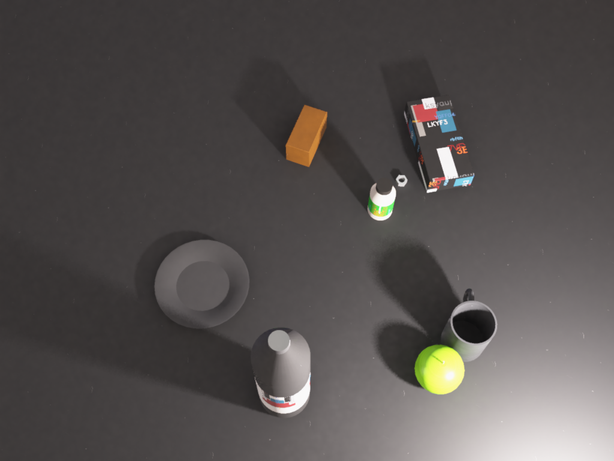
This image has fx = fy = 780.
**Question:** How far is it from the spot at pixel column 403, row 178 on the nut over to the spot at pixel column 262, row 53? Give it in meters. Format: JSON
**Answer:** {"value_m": 0.42}

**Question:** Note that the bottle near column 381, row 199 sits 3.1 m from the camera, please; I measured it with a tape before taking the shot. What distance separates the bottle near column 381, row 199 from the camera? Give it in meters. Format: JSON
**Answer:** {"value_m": 3.1}

